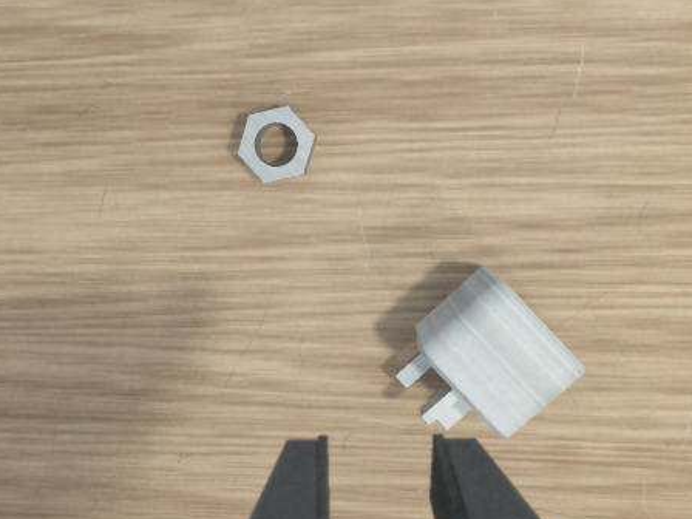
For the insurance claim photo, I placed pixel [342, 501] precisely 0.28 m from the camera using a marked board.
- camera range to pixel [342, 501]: 0.28 m.
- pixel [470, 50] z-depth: 0.256 m.
